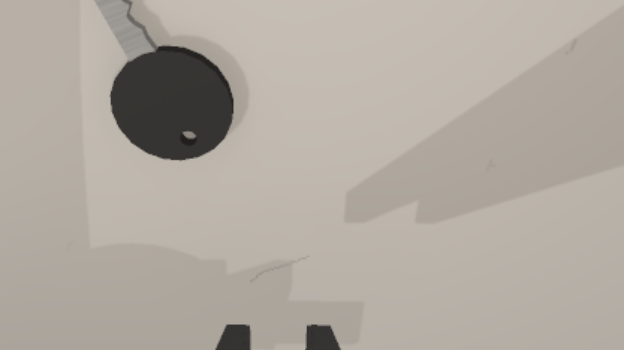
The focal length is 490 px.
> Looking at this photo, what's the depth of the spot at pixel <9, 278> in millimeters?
141 millimetres
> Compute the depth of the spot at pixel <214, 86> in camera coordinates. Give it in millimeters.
106 millimetres
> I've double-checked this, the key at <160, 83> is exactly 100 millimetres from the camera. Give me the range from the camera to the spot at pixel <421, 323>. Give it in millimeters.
152 millimetres
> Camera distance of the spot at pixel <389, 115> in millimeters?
111 millimetres
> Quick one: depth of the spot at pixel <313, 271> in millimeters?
138 millimetres
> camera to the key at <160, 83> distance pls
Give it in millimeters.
100 millimetres
